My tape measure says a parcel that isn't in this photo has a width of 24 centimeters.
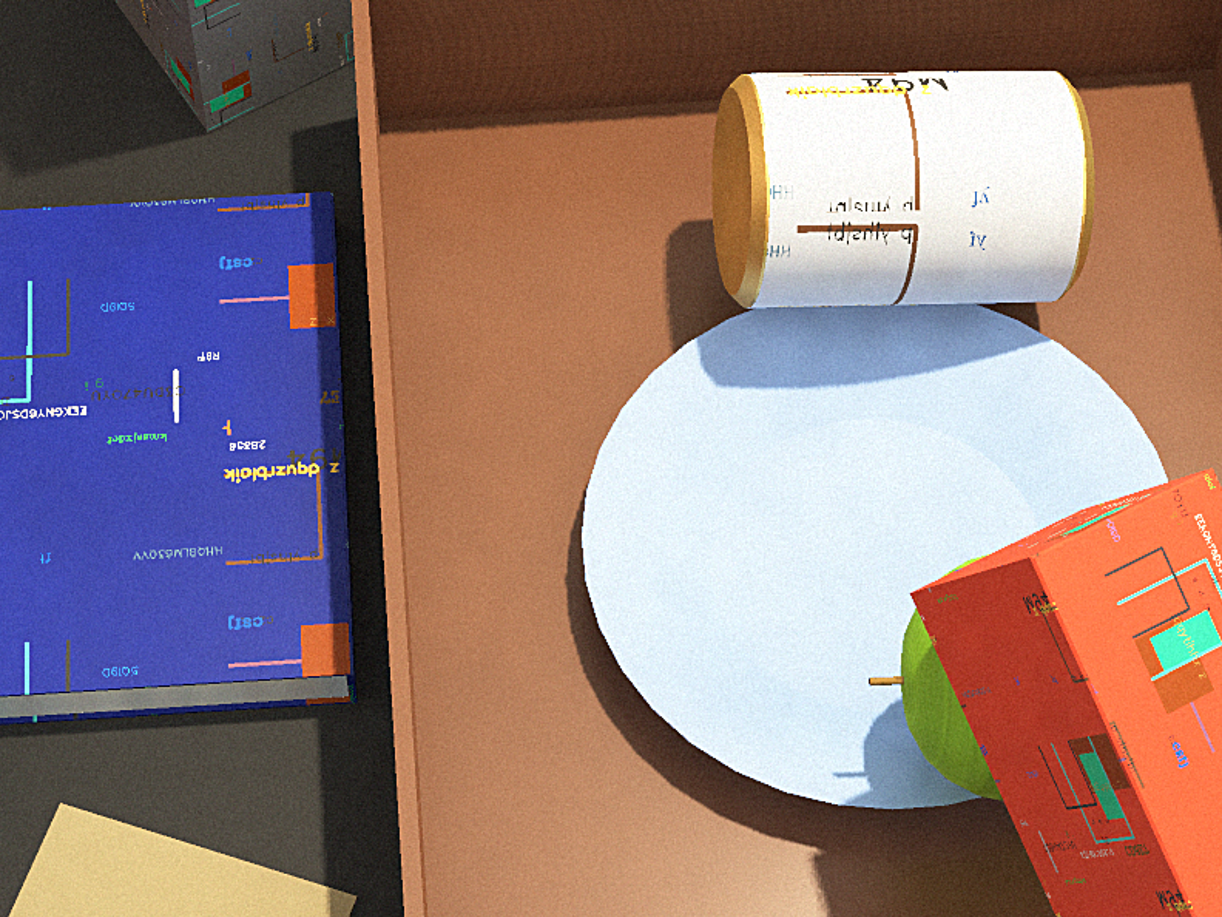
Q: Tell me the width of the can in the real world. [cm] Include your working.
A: Distance from the camera: about 112.4 cm
Edge pixels: (902, 73), (904, 303)
Apparent size = sqrt((904 - 902)^2 + (303 - 73)^2) = 230 px
Focal length: about 3550 px
True size = distance from the camera * apparent size / focal length = 112.4 * 230 / 3550 = 7.3 cm
